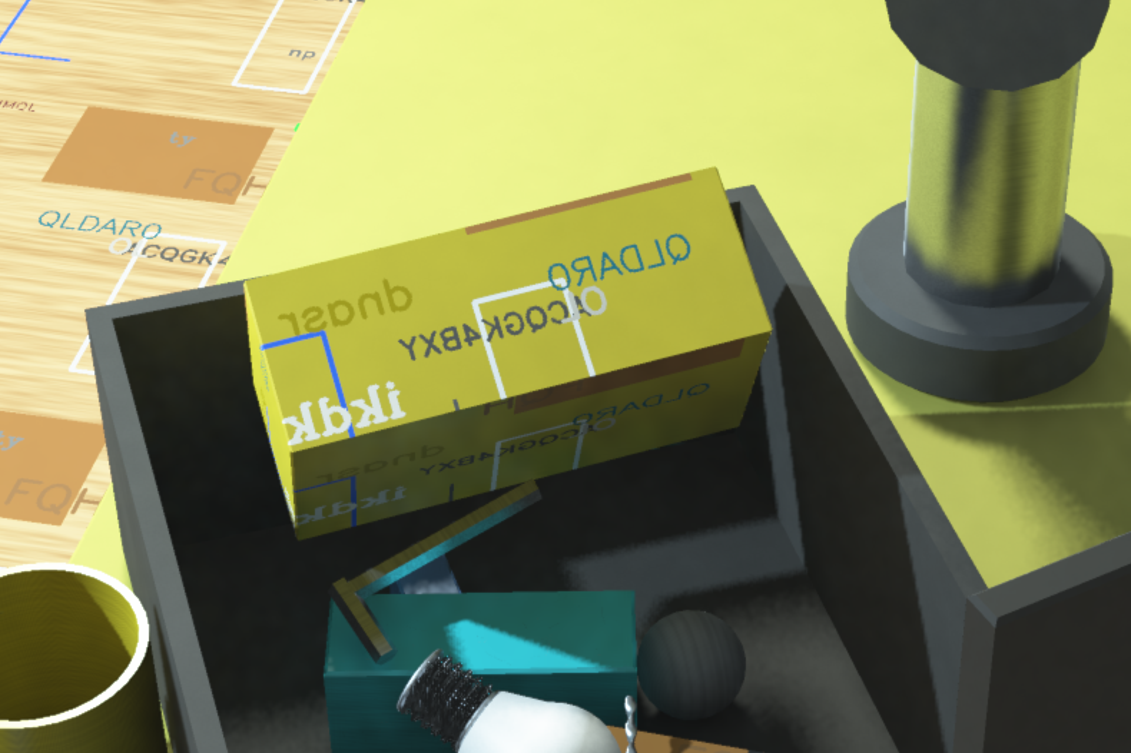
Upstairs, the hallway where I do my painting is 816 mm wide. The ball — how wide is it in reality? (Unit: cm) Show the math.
Distance ≈ 105.2 cm
Endpoints: (637, 664), (745, 664)
Span in pixels = 745 - 637 = 108 px
Focal length ≈ 2920 px
Physical span = distance × span in pixels / focal length = 105.2 × 108 / 2920 = 3.9 cm
